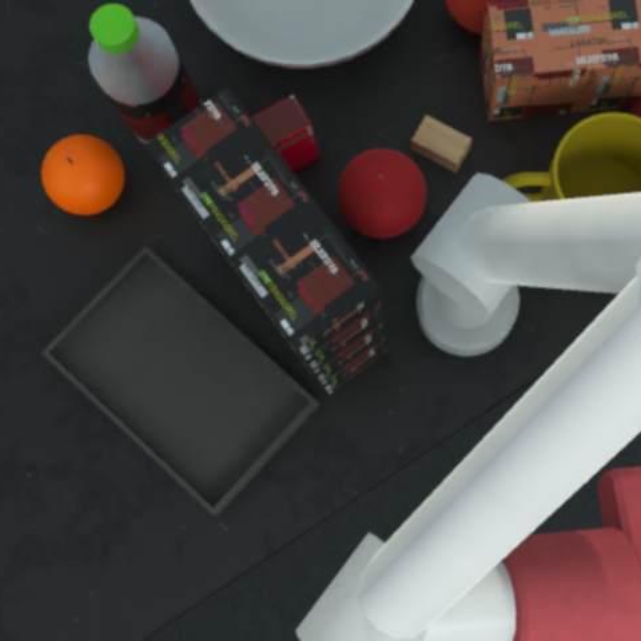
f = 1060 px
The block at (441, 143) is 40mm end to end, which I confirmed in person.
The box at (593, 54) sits 756mm from the camera.
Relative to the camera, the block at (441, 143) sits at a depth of 810mm.
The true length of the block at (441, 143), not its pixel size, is 40mm.
